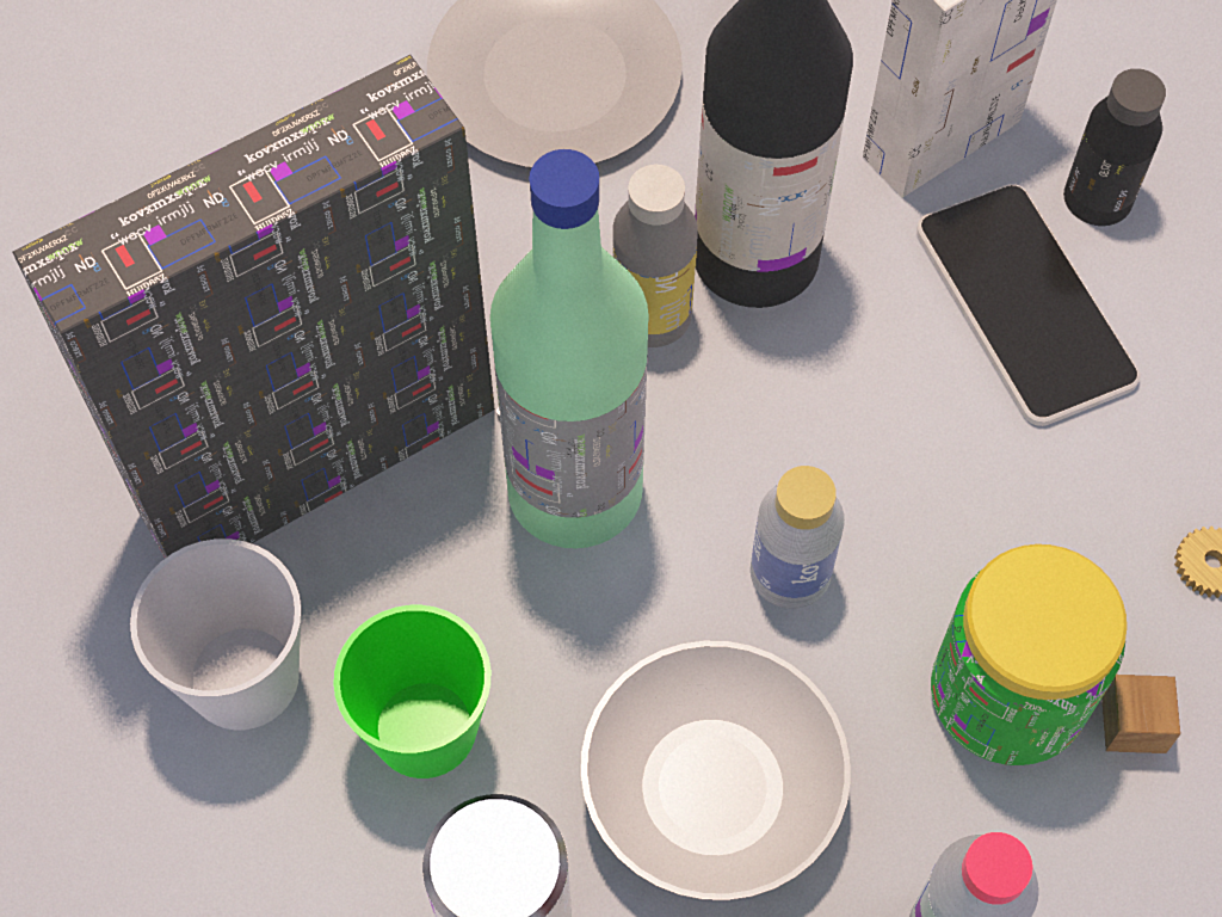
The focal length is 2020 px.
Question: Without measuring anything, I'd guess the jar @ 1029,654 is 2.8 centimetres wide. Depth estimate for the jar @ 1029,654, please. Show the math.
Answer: Actual size: about 8.1 cm
Edge pixels: (953, 617), (1104, 692)
Size in pixels = sqrt((1104 - 953)^2 + (692 - 617)^2) = 169 px
Depth = focal length * actual size / size in pixels = 2020 * 8.1 / 169 = 96.8 cm
